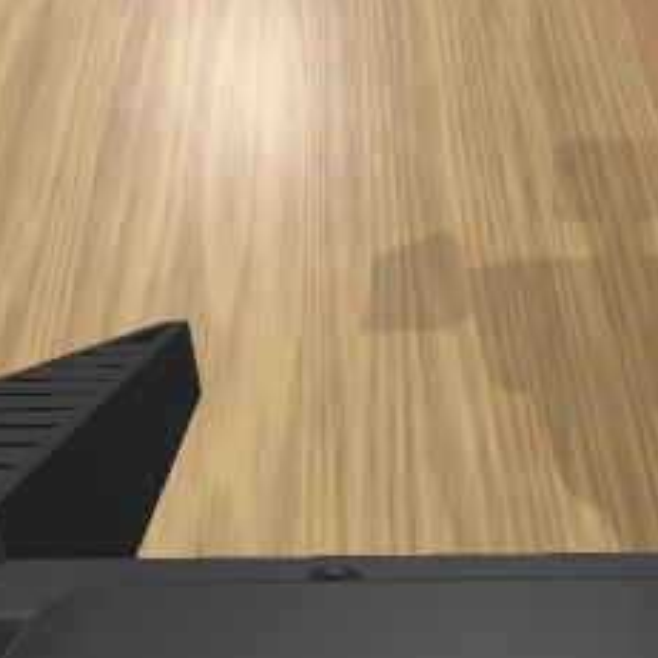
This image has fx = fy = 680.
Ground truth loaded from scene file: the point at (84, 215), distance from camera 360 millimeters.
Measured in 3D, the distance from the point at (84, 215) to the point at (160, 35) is 124 millimeters.
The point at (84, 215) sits 360 millimeters from the camera.
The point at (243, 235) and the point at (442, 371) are 124 millimeters apart.
